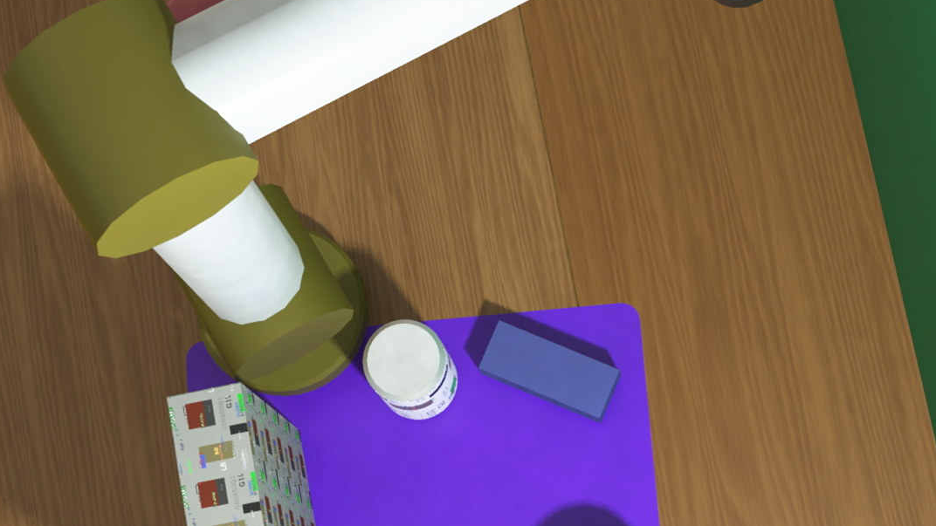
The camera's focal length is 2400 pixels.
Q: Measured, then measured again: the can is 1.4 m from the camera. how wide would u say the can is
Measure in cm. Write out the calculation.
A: Depth ≈ 140.0 cm (your figure)
Opposite edges: (376, 392), (444, 347)
Apparent size = sqrt((444 - 376)^2 + (392 - 347)^2) = 82 px
Real size = depth * apparent size / focal length = 140.0 * 82 / 2400 = 4.8 cm
